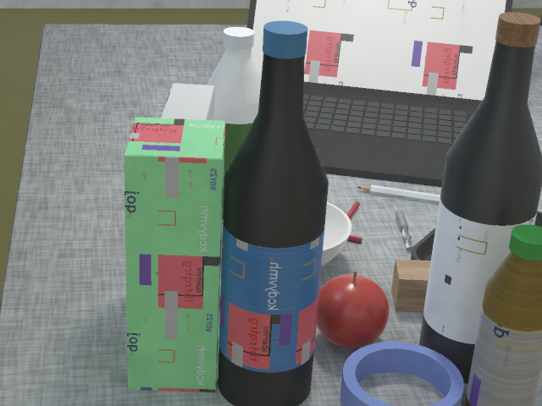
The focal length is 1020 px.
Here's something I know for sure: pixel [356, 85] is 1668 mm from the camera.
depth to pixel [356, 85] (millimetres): 1668
